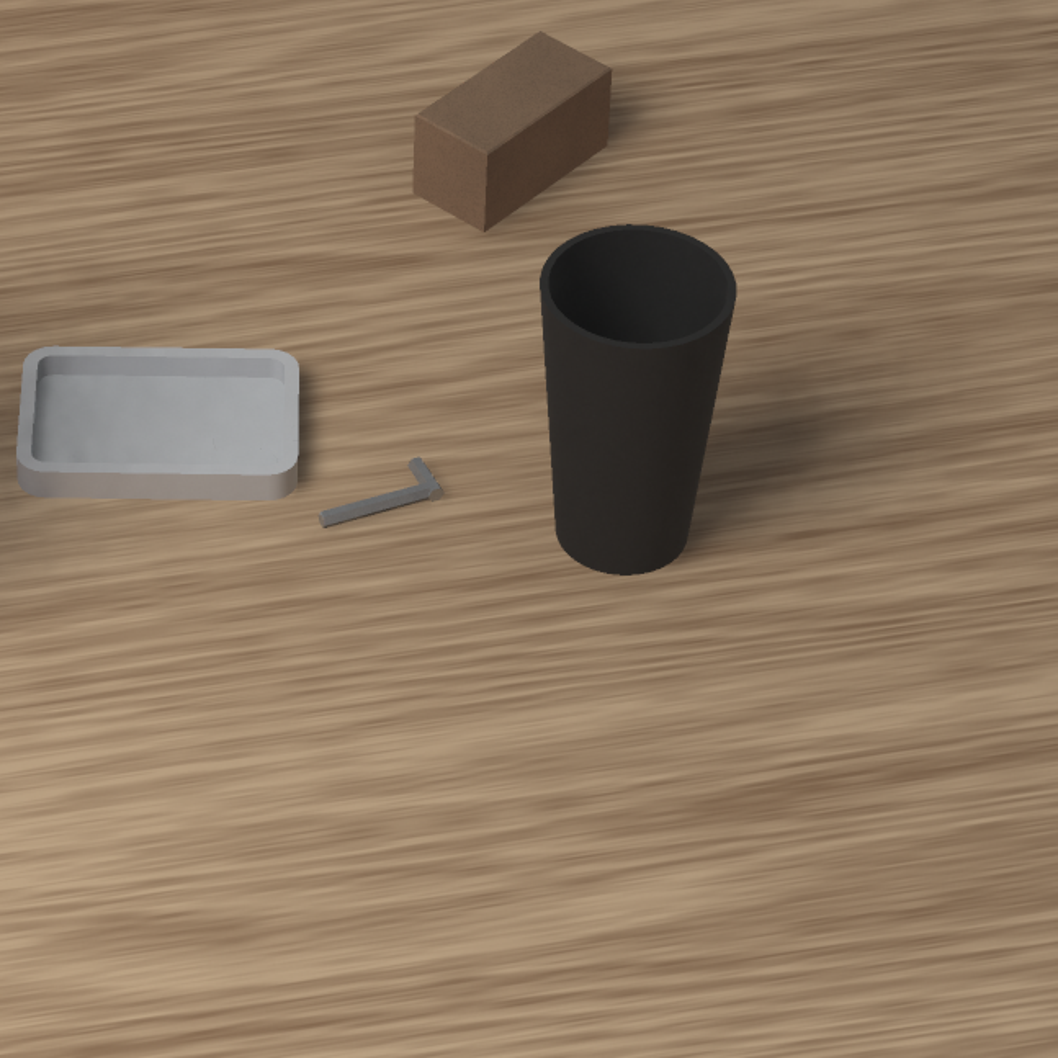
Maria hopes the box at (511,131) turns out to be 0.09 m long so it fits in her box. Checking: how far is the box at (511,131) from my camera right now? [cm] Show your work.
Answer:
True size ~ 8.8 cm
Edges: (419, 195), (603, 65)
Size in the image = sqrt((603 - 419)**2 + (195 - 65)**2) = 225 px
Focal length ~ 5040 px
Depth = focal length * true size / size in the image = 5040 * 8.8 / 225 = 197.1 cm
